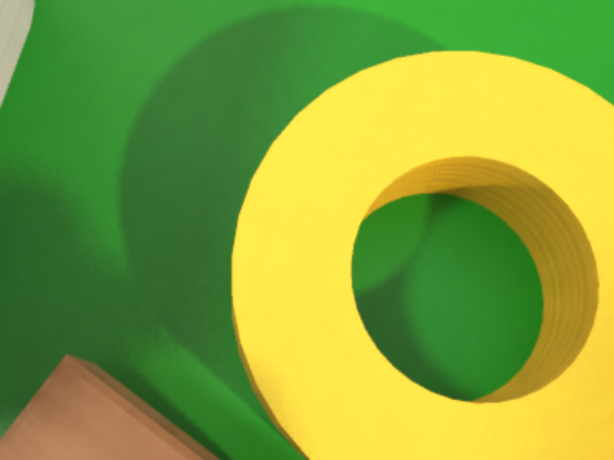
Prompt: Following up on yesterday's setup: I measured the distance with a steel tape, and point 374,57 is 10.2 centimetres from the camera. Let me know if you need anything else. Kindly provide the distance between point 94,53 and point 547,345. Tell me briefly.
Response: The vector from point 94,53 to point 547,345 has a length of 6.3 centimetres.

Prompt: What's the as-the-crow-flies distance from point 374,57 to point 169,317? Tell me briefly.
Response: Measured in 3D, the distance from point 374,57 to point 169,317 is 4.1 centimetres.

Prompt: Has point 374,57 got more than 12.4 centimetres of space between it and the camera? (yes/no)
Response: no

